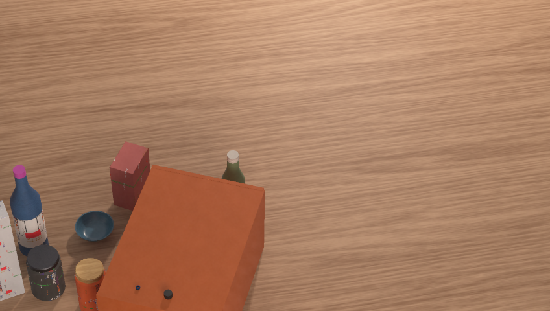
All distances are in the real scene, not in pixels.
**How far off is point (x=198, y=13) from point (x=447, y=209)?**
The distance is about 1.04 m.

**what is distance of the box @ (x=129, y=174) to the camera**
3.43 m.

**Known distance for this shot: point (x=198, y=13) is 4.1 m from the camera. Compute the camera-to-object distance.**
That's given as 4.1 m.

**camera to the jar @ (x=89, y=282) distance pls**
3.24 m from the camera.

